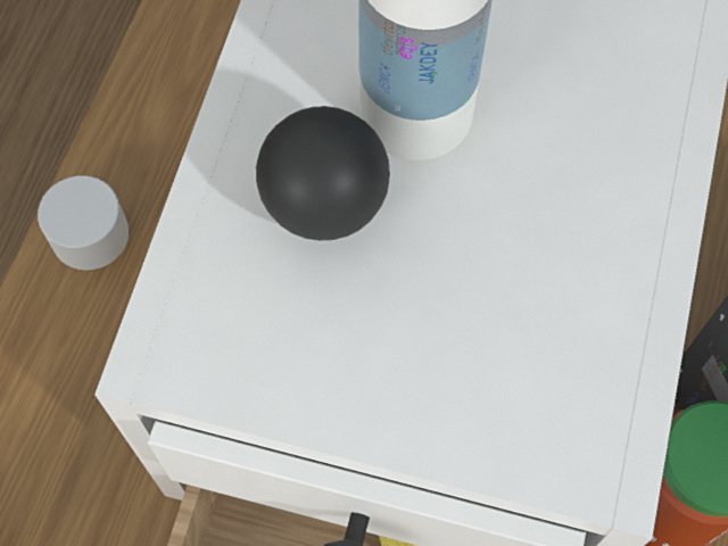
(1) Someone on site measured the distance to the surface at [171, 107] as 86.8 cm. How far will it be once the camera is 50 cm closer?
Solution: 36.8 cm.
